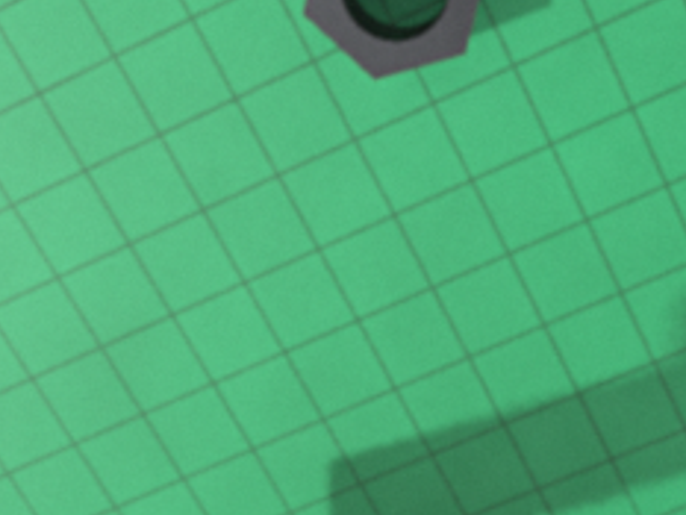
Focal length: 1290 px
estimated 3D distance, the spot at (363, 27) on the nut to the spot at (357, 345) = 3.8 cm.
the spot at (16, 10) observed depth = 13.6 cm.
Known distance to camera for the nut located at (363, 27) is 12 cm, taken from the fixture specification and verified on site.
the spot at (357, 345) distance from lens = 13.9 cm.
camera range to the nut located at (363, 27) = 12 cm.
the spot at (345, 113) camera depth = 13 cm.
